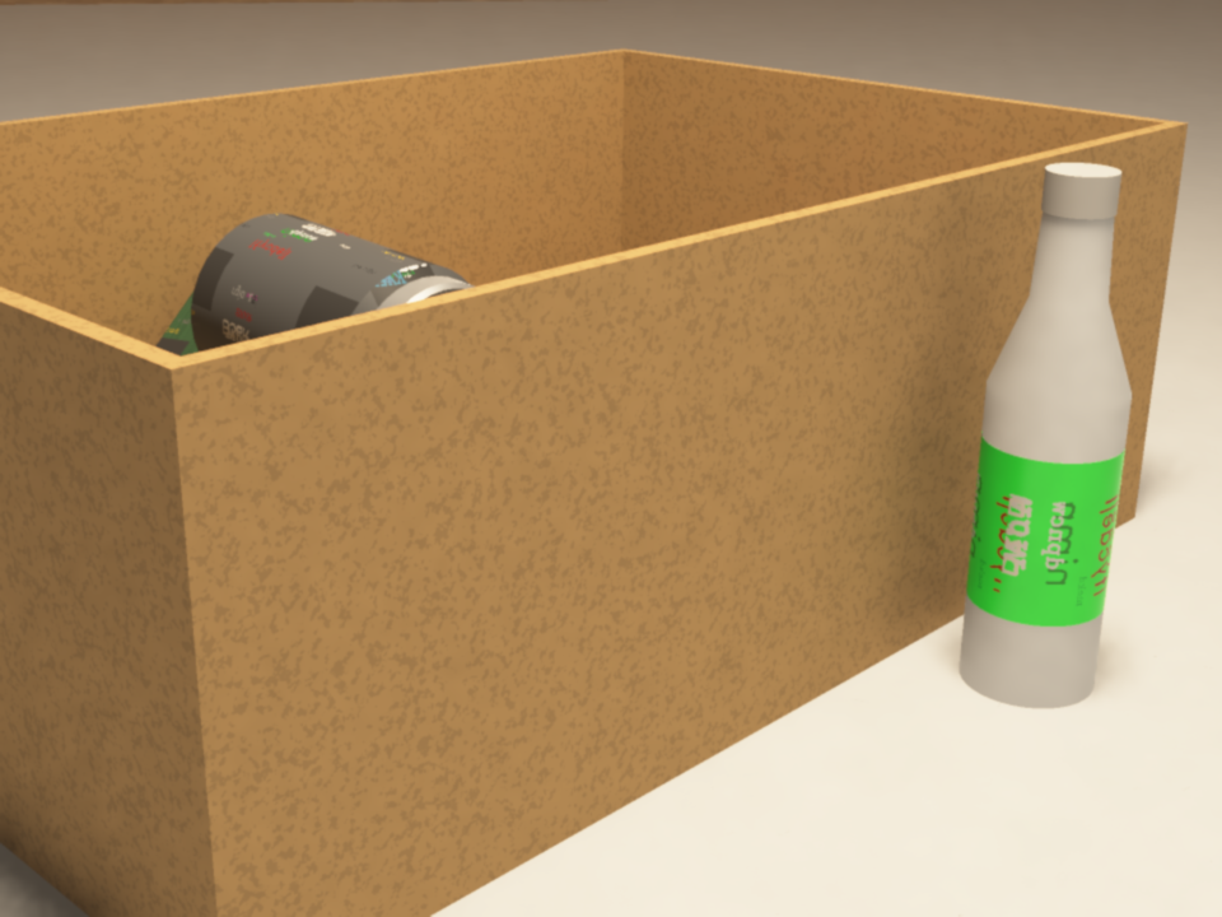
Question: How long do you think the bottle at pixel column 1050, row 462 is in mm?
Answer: The span of the bottle at pixel column 1050, row 462 along its longest direction is 235 mm.

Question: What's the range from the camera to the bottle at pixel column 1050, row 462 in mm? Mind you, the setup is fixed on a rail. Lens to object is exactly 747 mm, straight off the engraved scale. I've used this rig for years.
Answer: The camera depth at the bottle at pixel column 1050, row 462 is 747 mm.

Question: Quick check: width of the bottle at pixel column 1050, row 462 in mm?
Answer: The true width of the bottle at pixel column 1050, row 462 is 62 mm.

